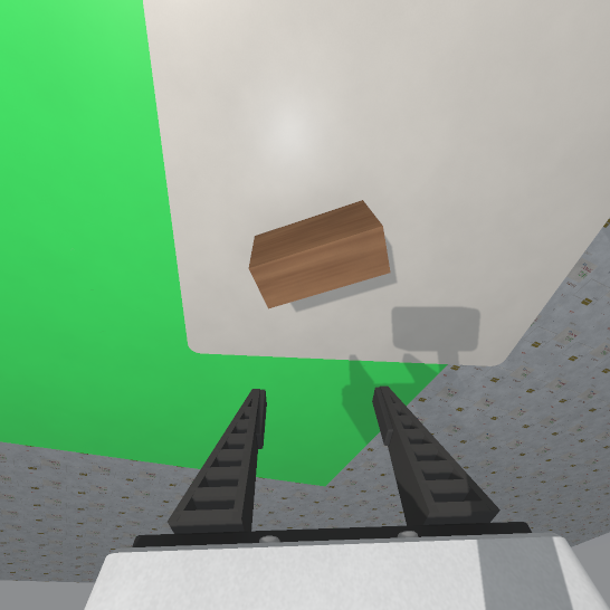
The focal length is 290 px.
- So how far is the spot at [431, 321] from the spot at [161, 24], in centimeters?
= 34.9
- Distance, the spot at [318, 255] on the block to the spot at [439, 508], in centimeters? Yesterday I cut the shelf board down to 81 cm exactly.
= 16.7
